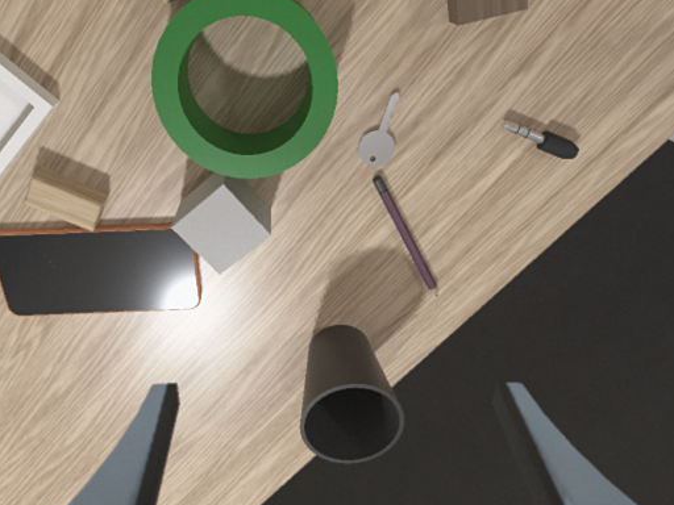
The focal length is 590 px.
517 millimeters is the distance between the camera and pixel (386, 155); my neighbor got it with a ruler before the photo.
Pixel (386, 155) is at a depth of 517 millimeters.
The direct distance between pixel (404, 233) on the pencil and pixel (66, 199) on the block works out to 295 millimeters.
